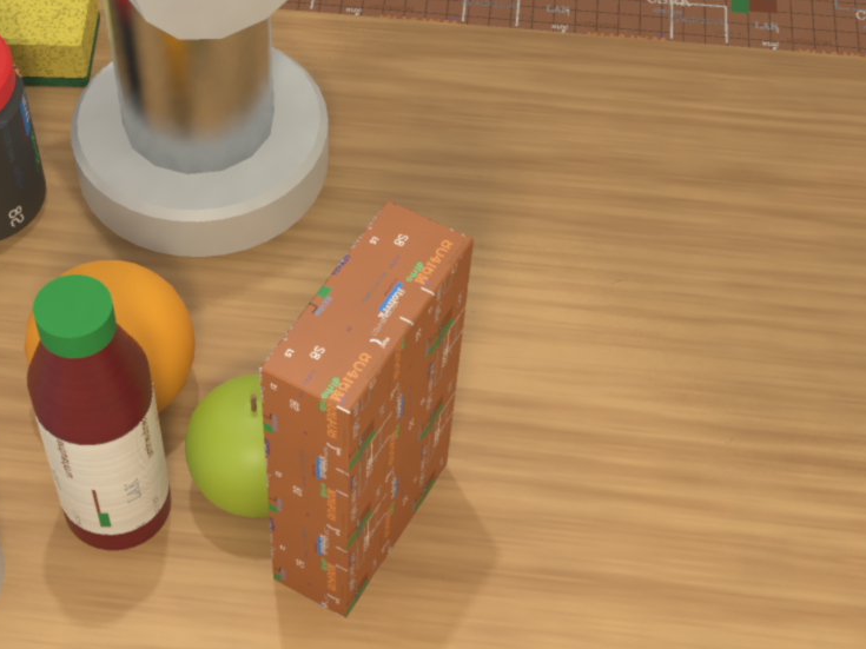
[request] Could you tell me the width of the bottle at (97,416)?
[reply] 4.7 centimeters, roughly.
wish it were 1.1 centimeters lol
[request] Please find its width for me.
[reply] My estimate is 4.7 centimeters.
